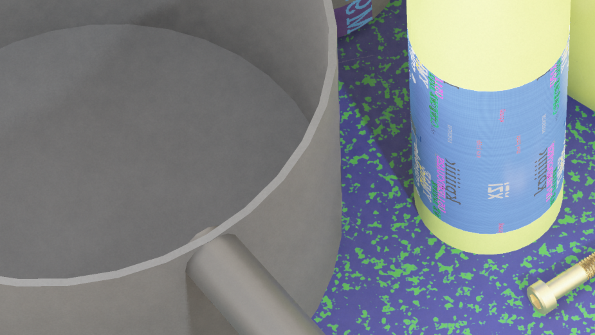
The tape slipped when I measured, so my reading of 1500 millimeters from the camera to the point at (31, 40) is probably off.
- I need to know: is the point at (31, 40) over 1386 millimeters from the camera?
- Nope.
